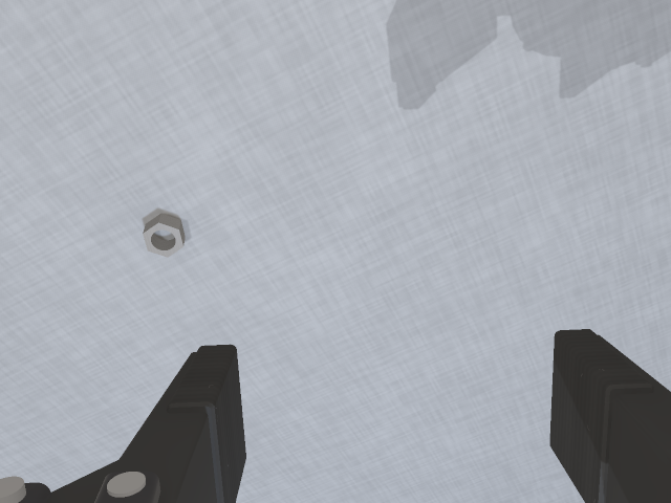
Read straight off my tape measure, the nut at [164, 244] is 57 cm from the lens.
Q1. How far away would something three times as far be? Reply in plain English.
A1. It works out to 171 cm.

